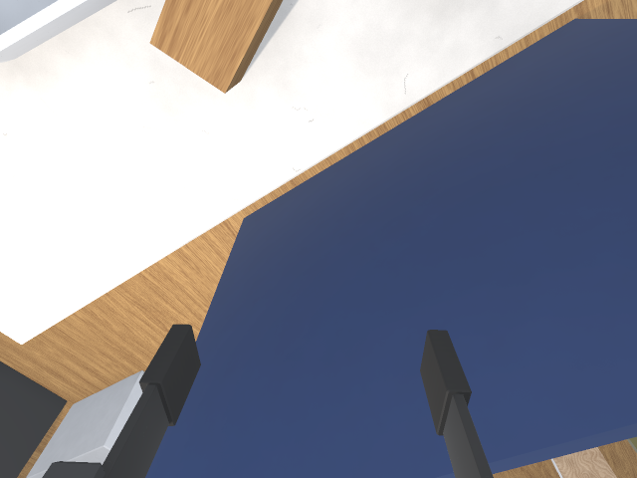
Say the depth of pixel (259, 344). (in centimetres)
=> 60.1 cm
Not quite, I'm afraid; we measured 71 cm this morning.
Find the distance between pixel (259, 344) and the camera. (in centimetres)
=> 71 cm
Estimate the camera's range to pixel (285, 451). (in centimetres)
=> 48.8 cm
